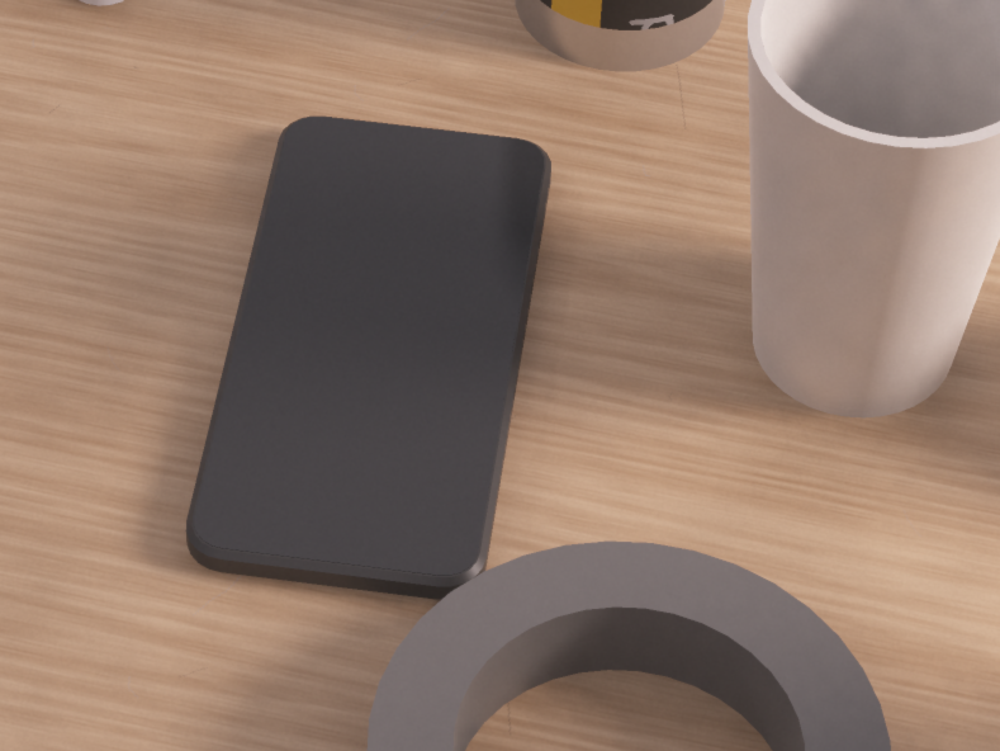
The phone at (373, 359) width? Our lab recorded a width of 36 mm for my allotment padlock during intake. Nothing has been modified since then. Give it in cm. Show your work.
Depth: about 81.0 cm
Opposite edges: (232, 332), (516, 379)
Apparent span = sqrt((516 - 232)^2 + (379 - 332)^2) = 288 px
Focal length: about 3340 px
Actual span = depth * apparent span / focal length = 81.0 * 288 / 3340 = 7.0 cm
